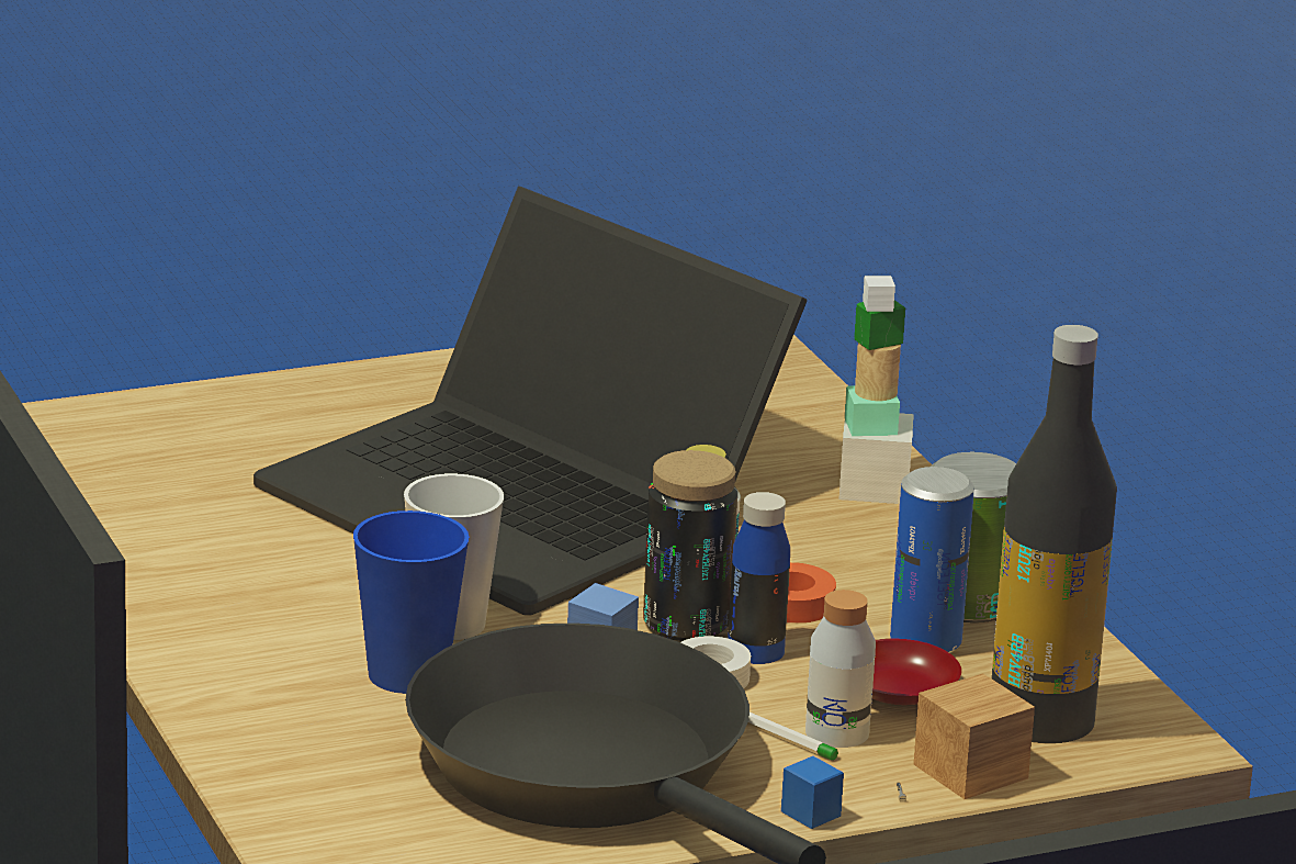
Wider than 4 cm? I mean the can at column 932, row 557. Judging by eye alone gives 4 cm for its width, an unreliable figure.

Yes

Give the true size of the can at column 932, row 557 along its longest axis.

I'd say 13 cm.

